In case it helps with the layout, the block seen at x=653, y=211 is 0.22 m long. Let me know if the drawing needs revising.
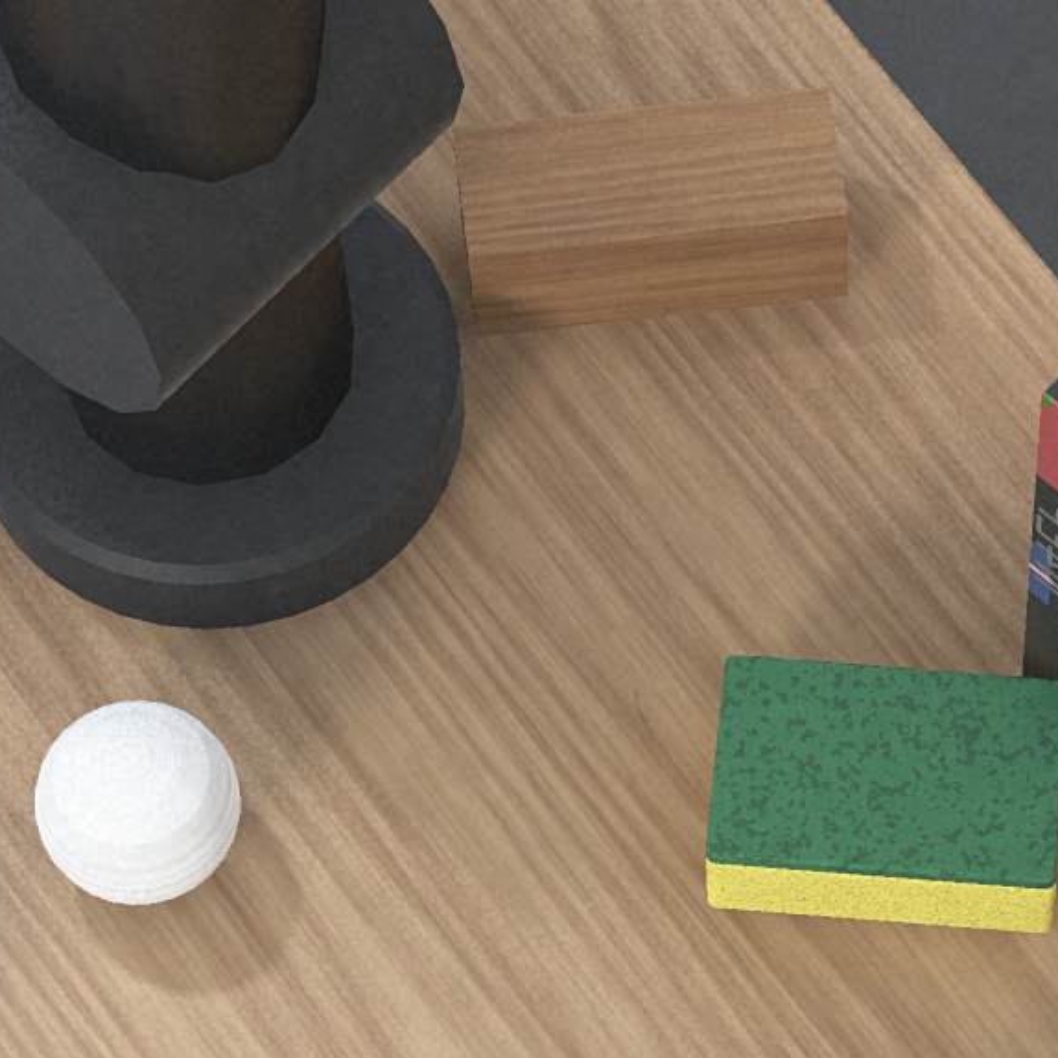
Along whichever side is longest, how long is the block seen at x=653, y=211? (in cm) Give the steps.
Actual size: about 22.0 cm, as given
Answer: 22.0 cm
